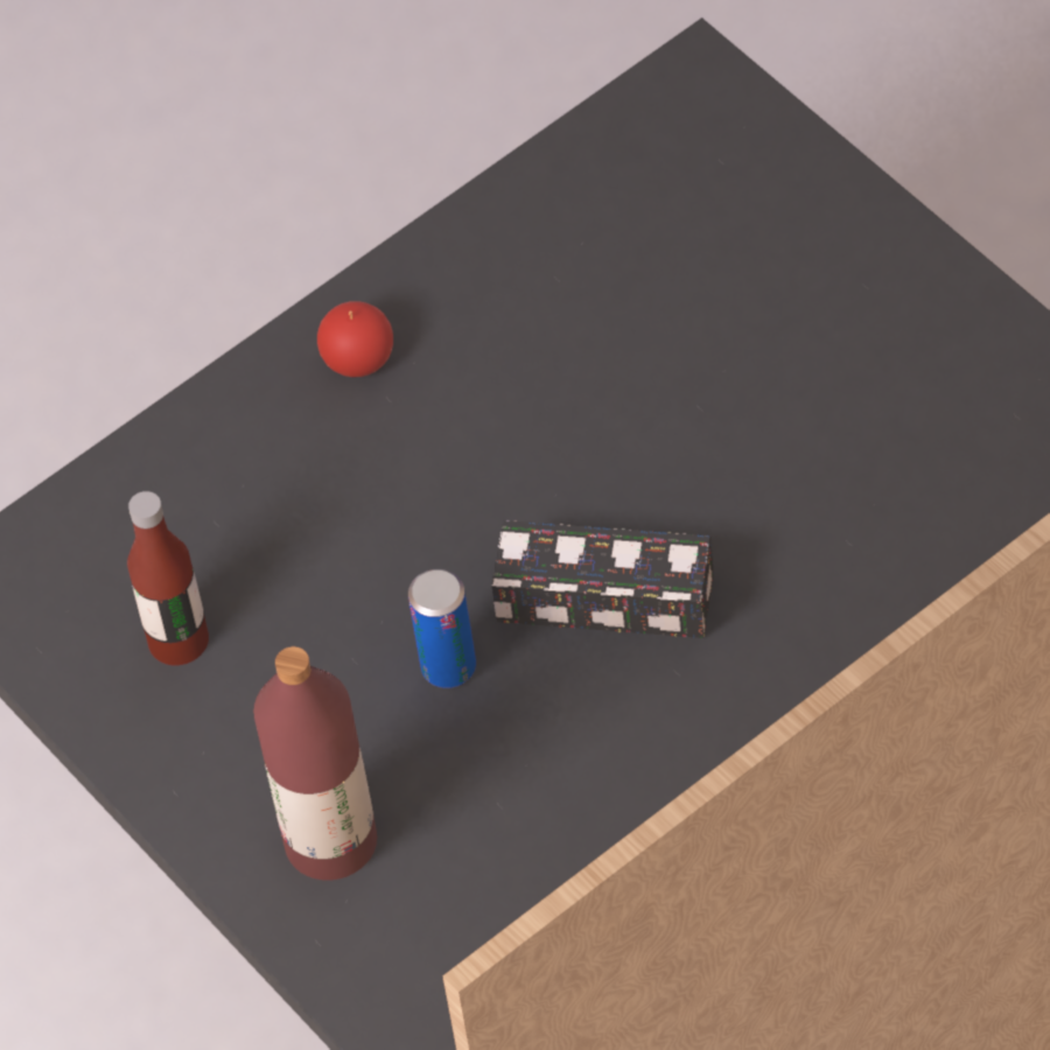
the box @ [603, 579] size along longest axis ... 0.7 feet
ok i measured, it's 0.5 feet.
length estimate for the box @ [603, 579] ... 0.5 feet
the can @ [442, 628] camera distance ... 11 feet
